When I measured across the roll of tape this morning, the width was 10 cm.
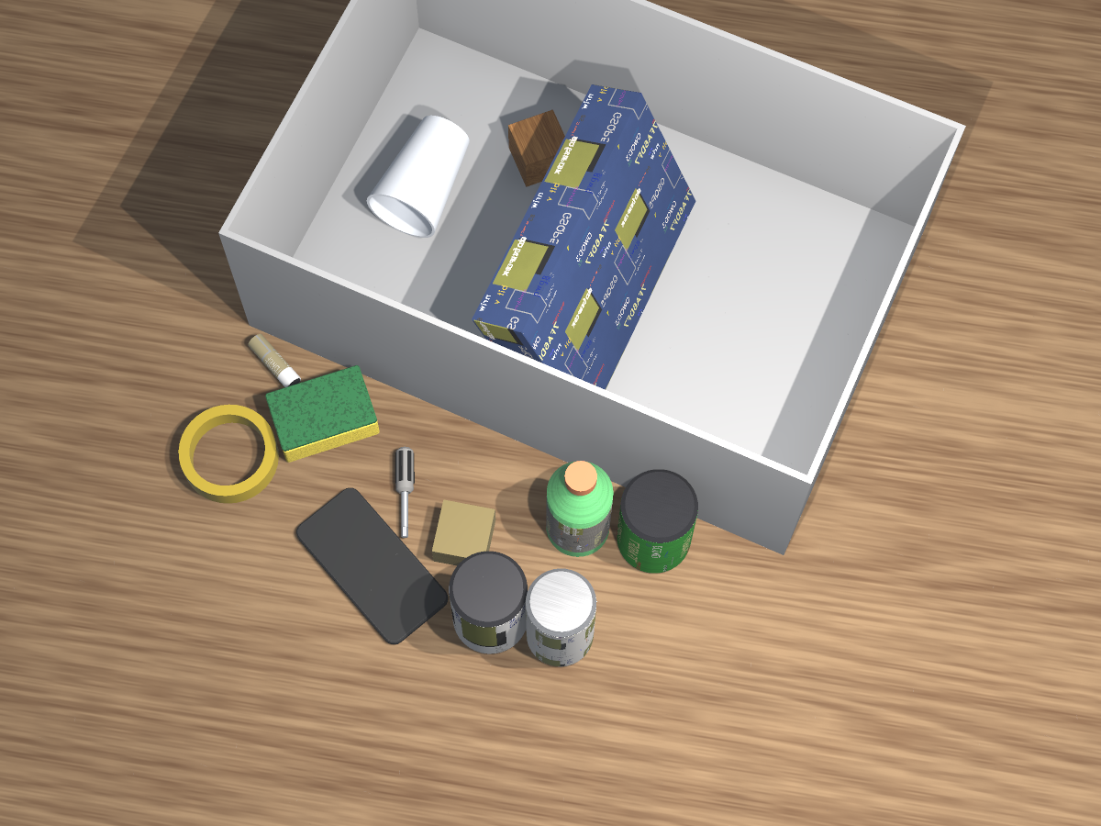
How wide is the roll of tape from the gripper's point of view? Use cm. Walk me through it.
Physical span = 10.0 cm (from the question)
Answer: 10.0 cm
